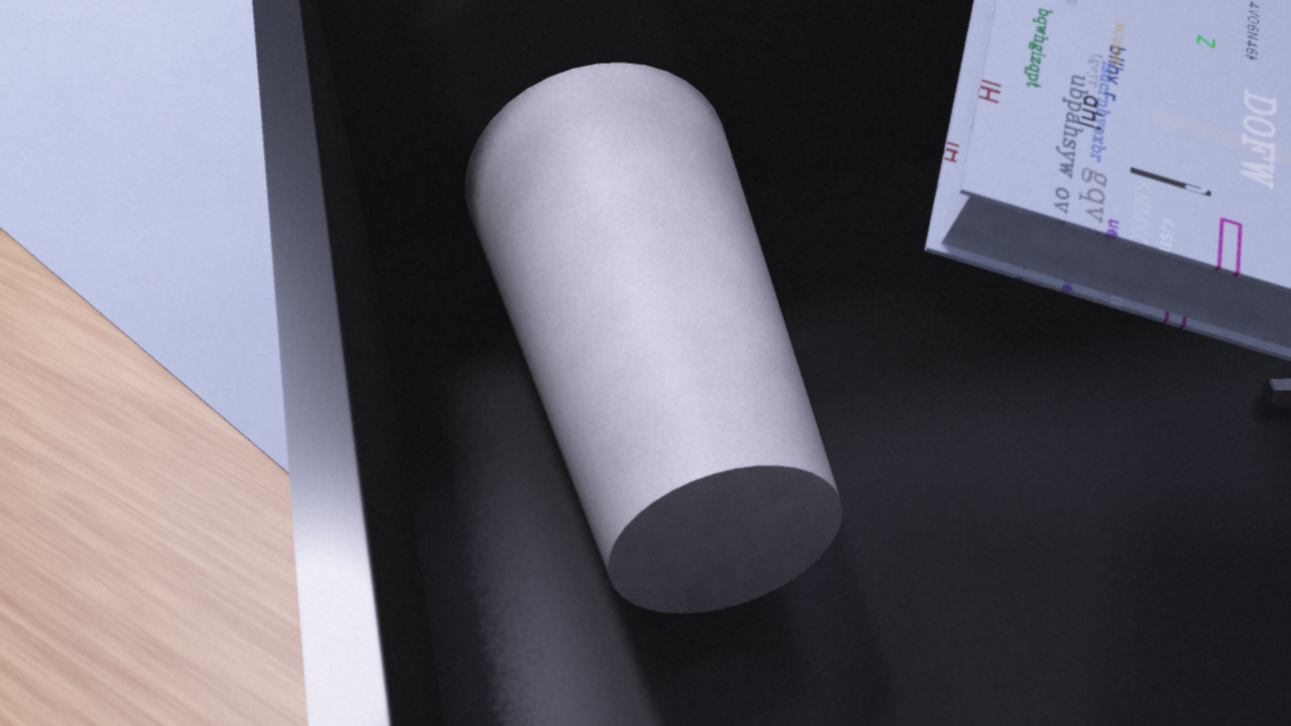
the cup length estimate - 12 cm
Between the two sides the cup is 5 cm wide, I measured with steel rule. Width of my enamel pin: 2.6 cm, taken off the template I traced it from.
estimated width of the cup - 5 cm
